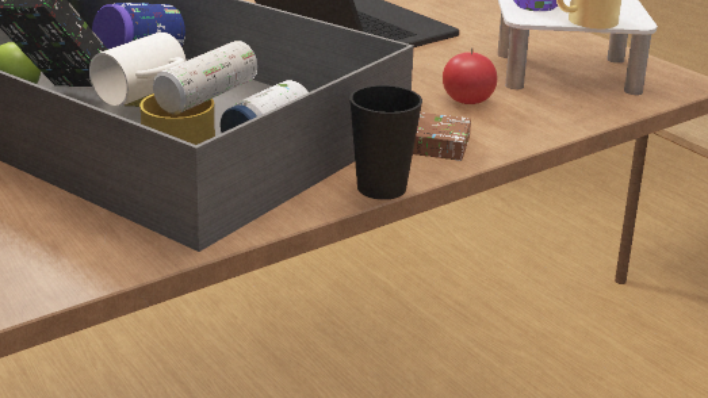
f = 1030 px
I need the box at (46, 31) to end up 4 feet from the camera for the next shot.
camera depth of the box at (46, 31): 4.4 feet
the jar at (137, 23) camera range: 4.7 feet
